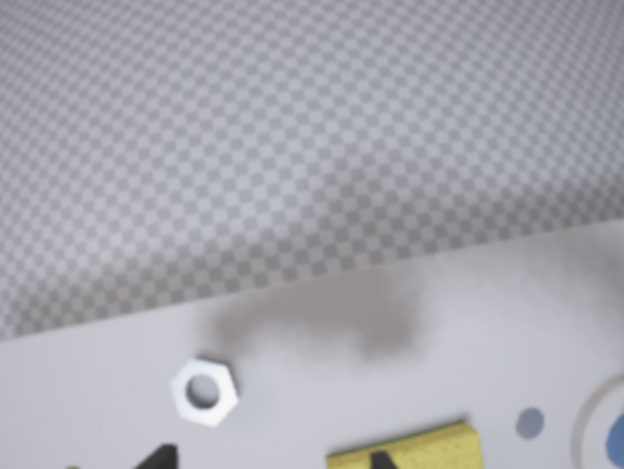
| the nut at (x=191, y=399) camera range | 25.9 centimetres |
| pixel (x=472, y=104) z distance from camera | 105.9 centimetres |
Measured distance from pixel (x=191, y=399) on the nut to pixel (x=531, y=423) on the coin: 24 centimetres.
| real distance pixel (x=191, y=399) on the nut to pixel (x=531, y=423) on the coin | 24 centimetres |
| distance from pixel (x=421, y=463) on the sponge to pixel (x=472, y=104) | 101.3 centimetres |
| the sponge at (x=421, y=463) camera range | 23.6 centimetres |
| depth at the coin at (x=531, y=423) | 26.7 centimetres |
